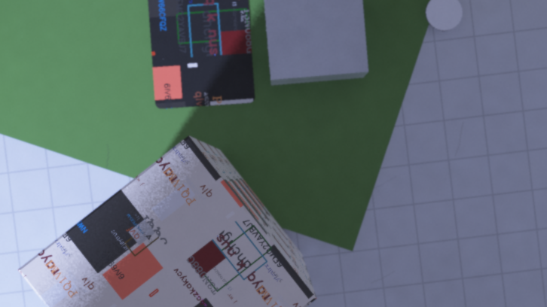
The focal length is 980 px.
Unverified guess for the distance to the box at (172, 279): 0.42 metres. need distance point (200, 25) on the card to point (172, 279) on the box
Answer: Somewhere around 0.224 metres.
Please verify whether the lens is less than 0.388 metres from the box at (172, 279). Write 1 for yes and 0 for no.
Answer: 1
